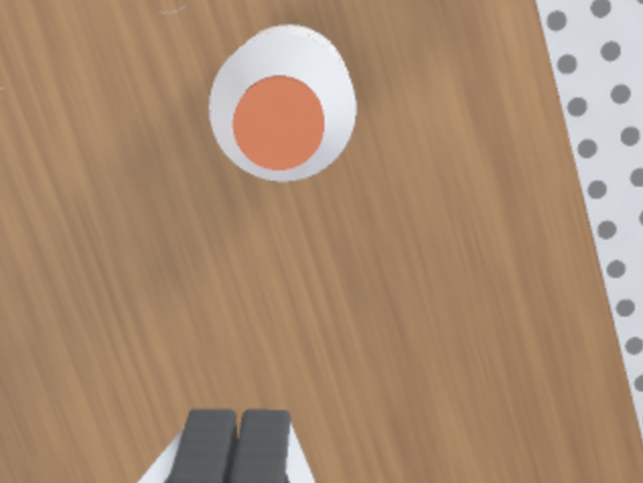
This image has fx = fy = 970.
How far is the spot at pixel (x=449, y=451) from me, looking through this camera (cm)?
49 centimeters
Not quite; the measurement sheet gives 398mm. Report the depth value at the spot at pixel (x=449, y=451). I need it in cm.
39.8 centimeters
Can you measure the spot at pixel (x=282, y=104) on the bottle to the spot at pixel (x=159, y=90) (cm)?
12 centimeters
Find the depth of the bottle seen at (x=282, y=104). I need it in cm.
25.3 centimeters
